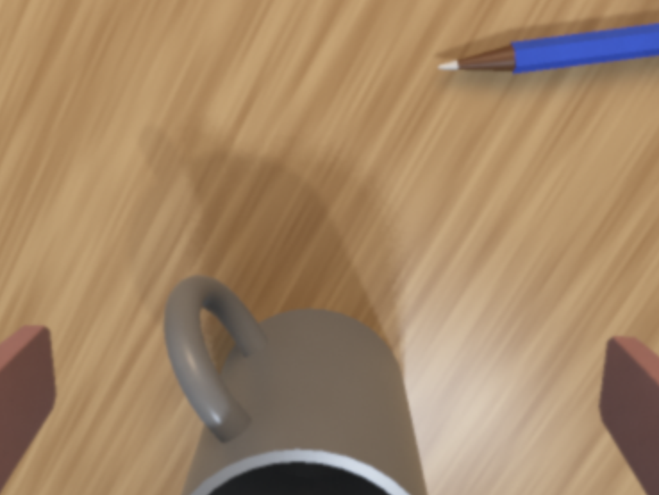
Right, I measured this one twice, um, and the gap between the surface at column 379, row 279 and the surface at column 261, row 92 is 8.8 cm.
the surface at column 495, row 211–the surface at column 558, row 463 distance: 11.5 cm.
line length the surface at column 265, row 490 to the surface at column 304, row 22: 18.5 cm.
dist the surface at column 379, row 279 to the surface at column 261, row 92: 8.8 cm.
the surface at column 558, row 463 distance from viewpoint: 30.2 cm.
